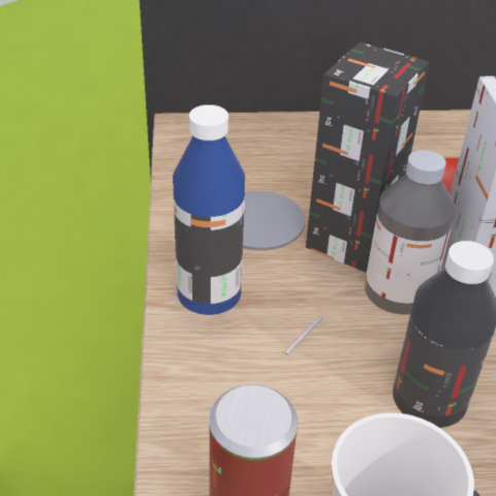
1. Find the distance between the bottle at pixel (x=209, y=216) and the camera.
Around 64 cm
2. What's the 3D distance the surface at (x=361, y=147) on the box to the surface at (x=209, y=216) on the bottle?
Around 14.9 cm
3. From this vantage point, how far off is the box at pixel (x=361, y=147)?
Around 67.9 cm
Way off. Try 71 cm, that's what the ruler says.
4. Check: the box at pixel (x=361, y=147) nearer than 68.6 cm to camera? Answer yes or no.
No
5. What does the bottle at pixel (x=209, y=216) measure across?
Around 6 cm
